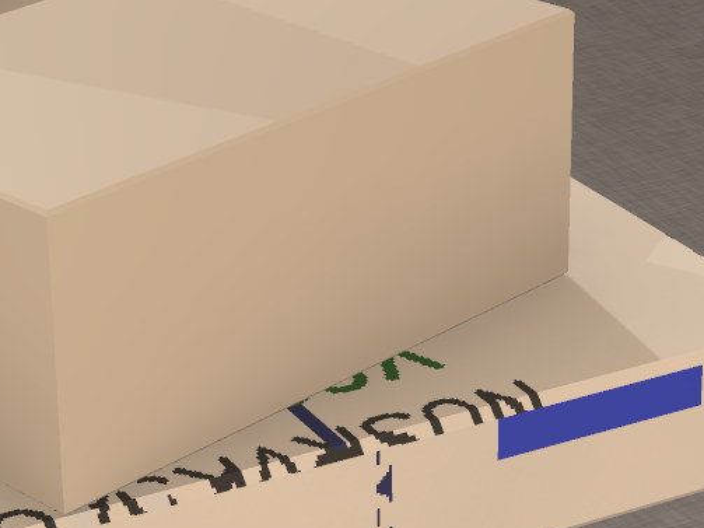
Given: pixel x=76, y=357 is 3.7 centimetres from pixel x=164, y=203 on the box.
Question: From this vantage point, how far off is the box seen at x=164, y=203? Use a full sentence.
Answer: Relative to the camera, the box seen at x=164, y=203 sits at a depth of 55.4 centimetres.

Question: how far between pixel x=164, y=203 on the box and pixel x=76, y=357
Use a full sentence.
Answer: The 3D distance between pixel x=164, y=203 on the box and pixel x=76, y=357 comes to 3.7 centimetres.

